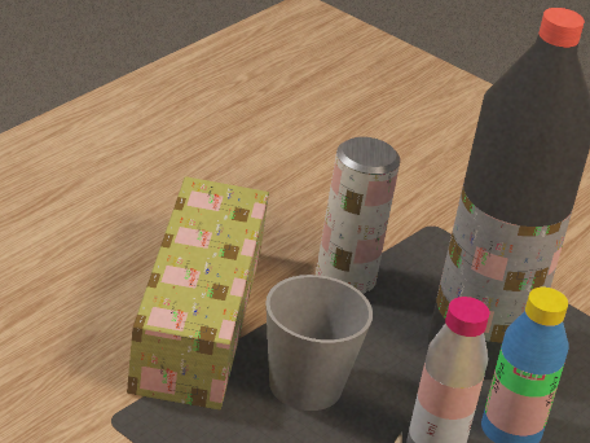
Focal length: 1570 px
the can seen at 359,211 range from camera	129.2cm
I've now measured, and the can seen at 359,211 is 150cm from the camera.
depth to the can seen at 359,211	150cm
